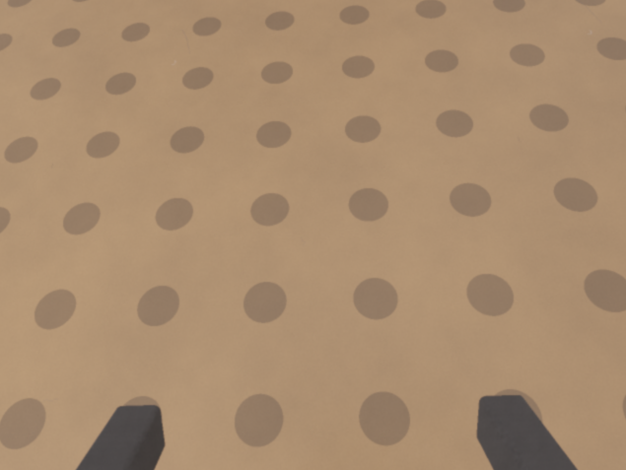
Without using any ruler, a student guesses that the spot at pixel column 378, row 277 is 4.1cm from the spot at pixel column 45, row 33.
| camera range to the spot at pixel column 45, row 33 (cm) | 33.2 |
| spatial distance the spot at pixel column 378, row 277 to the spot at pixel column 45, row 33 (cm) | 30.7 |
